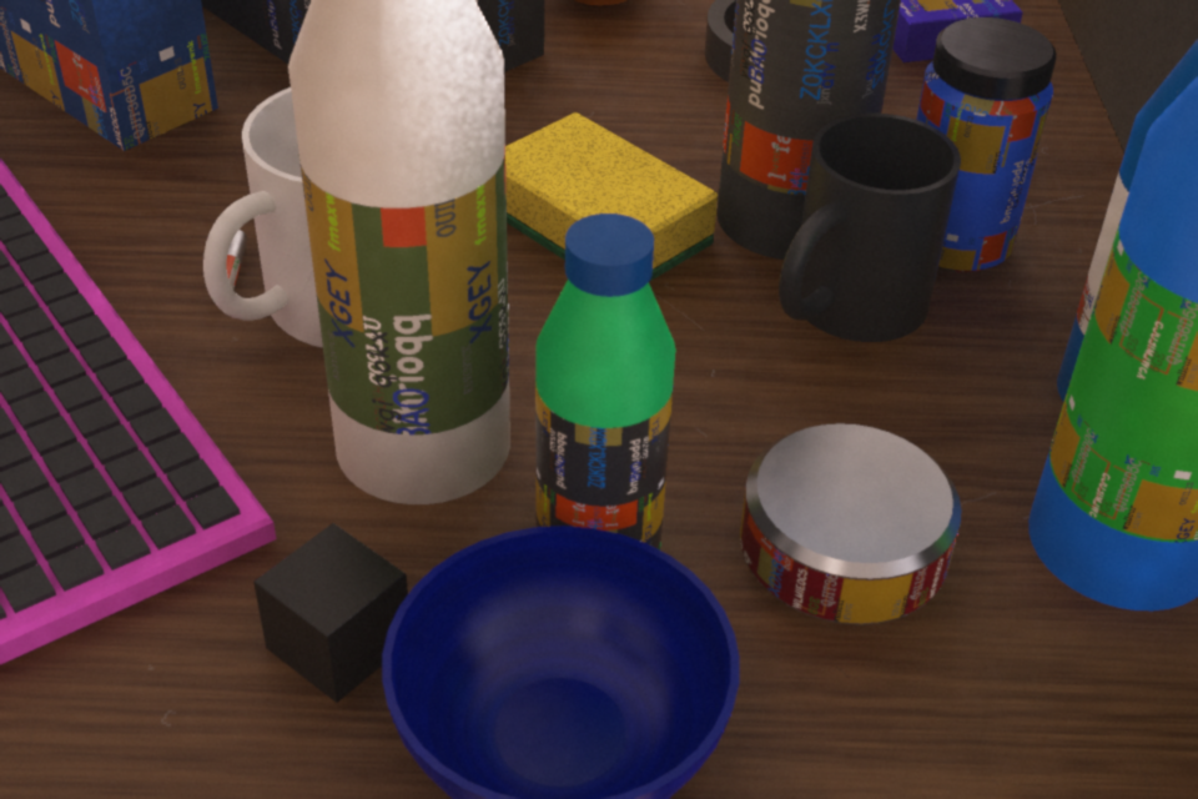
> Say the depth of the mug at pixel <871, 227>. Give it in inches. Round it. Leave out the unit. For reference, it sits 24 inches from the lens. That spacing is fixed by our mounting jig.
24
